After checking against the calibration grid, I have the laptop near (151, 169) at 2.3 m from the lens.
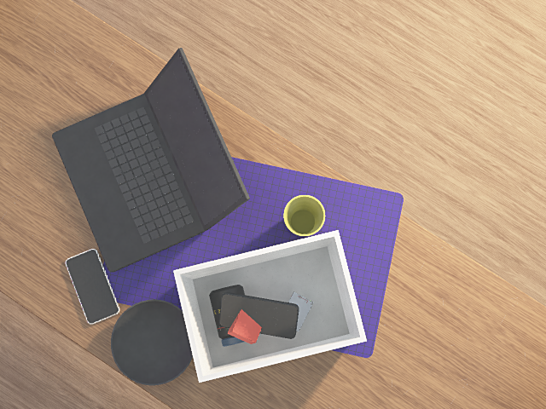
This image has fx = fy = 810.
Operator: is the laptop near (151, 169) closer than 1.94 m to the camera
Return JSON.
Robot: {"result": false}
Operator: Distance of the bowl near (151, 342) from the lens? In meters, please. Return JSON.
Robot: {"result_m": 2.25}
